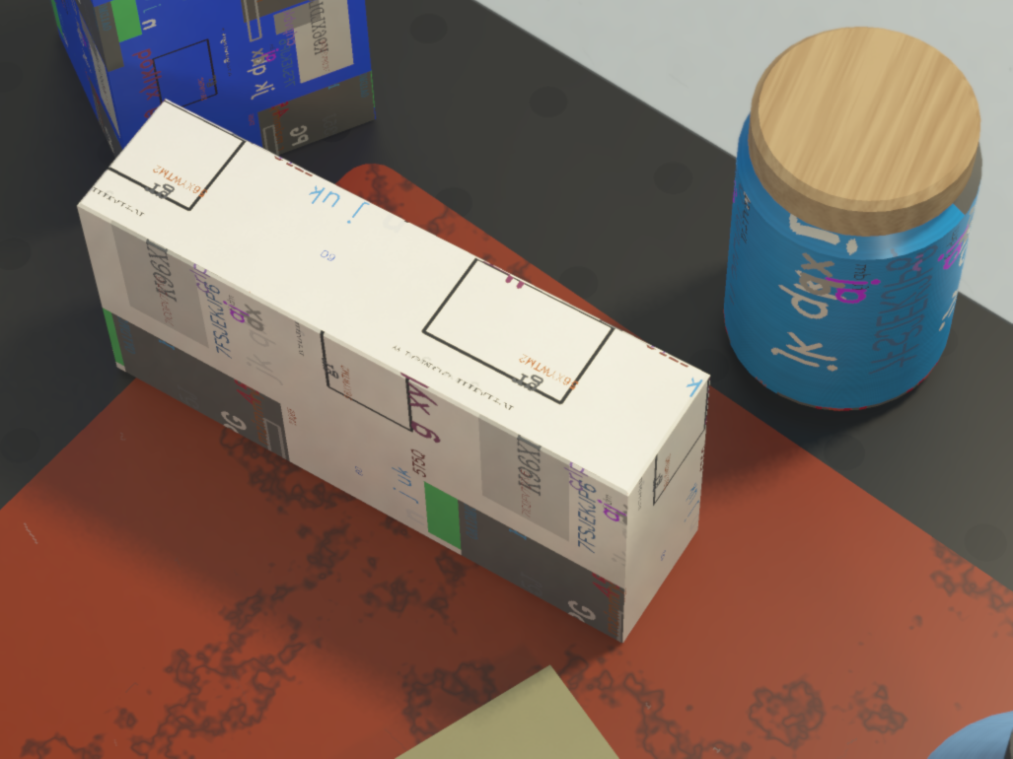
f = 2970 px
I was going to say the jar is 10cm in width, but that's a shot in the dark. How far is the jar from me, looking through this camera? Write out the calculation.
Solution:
Real size ~ 6.1 cm
Edges: (733, 206), (970, 230)
Size in the image = sqrt((970 - 733)**2 + (230 - 206)**2) = 238 px
Distance = focal length * real size / size in the image = 2970 * 6.1 / 238 = 76.1 cm
